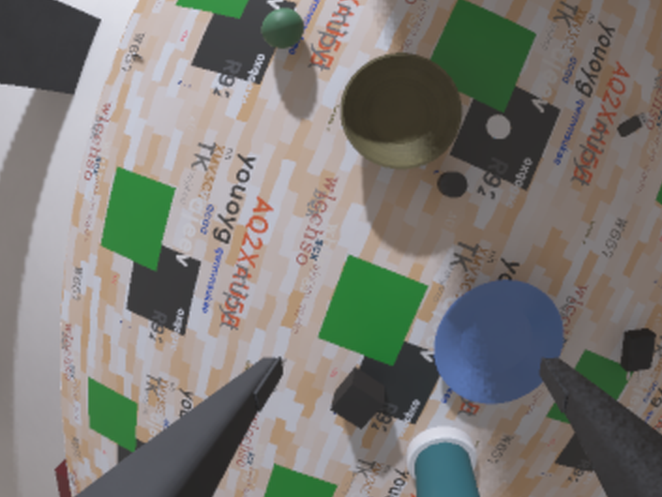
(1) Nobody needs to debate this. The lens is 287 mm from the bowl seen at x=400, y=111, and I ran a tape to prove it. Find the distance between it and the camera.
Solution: Measured from the camera, the bowl seen at x=400, y=111 is 287 mm away.
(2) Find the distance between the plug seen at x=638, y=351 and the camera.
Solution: In camera coordinates, the plug seen at x=638, y=351 has a depth of 273 mm.
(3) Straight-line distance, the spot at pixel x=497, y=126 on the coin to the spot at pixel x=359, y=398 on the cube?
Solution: The spot at pixel x=497, y=126 on the coin and the spot at pixel x=359, y=398 on the cube are 233 mm apart.
